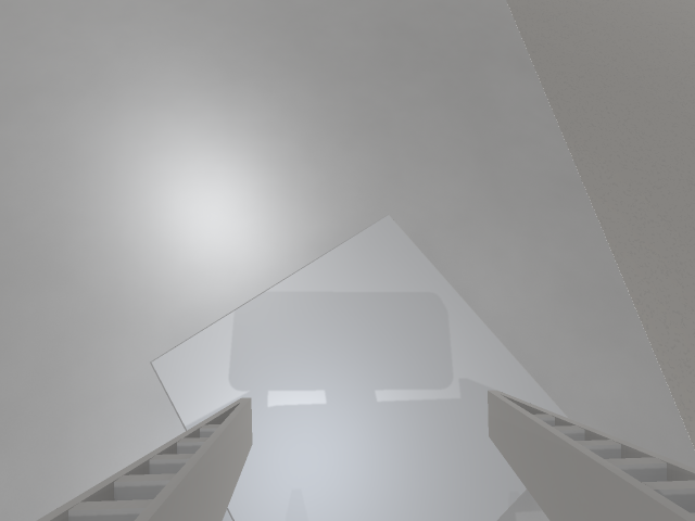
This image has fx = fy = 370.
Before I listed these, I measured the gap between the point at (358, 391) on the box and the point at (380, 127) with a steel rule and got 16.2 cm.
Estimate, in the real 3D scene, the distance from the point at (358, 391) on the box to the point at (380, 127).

16.2 cm, going by the figure you gave.

